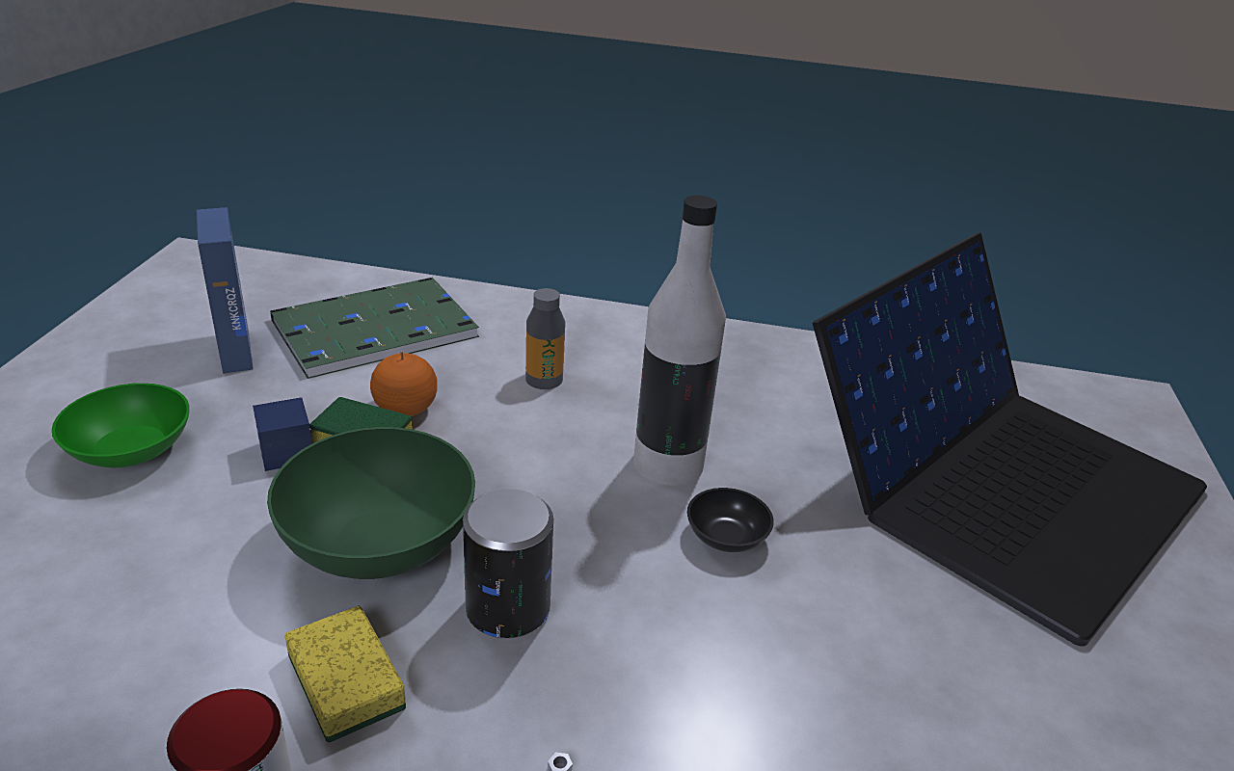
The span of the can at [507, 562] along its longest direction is 12.6 cm.
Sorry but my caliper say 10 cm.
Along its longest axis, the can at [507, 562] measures 10 cm.
